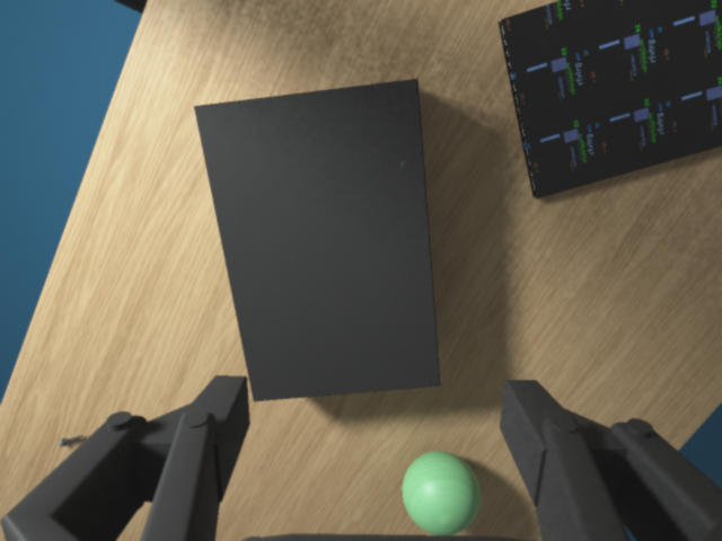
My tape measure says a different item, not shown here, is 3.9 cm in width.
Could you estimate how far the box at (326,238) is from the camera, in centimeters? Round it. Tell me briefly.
Maybe 33 cm.
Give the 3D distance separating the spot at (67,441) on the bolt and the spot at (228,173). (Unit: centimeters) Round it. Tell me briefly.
Just about 32 cm.
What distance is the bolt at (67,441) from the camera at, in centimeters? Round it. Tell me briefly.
Maybe 45 cm.
